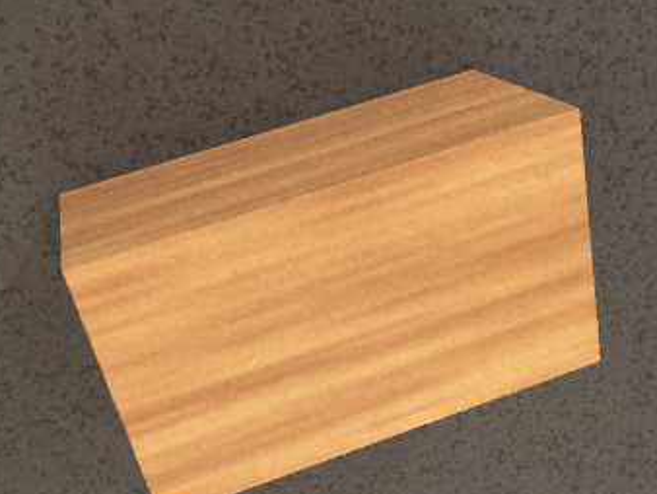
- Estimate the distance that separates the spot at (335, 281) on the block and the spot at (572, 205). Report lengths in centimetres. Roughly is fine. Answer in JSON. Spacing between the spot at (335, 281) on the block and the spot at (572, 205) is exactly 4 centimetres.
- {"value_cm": 4}
